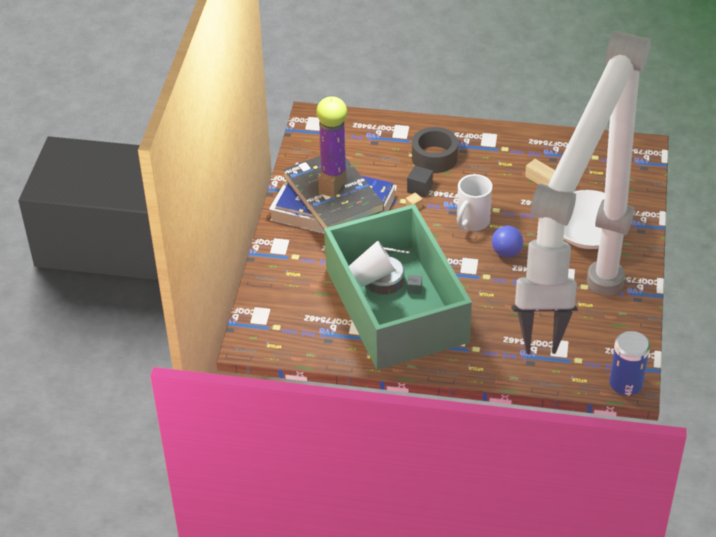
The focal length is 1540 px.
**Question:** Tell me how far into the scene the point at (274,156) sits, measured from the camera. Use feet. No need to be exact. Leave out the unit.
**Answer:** 15

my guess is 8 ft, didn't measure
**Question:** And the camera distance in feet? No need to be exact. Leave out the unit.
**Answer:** 15

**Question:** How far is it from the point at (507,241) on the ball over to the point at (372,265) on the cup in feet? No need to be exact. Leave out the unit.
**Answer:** 1

